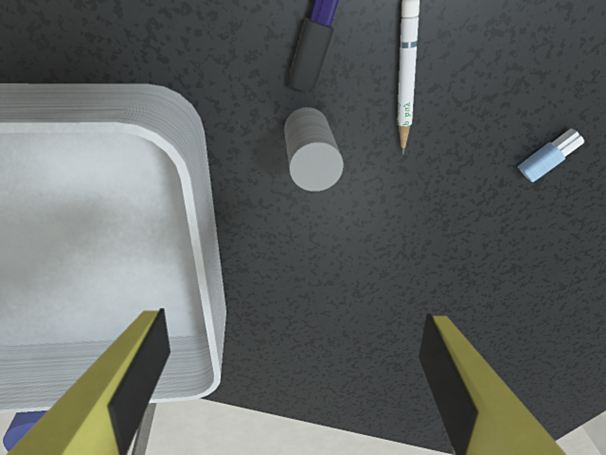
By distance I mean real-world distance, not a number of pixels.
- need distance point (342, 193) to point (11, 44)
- About 21.6 cm, straight-line.
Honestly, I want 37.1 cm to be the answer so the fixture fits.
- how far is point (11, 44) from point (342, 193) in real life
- Close to 21.6 cm.
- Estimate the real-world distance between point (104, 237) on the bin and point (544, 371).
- Somewhere around 48.1 cm.
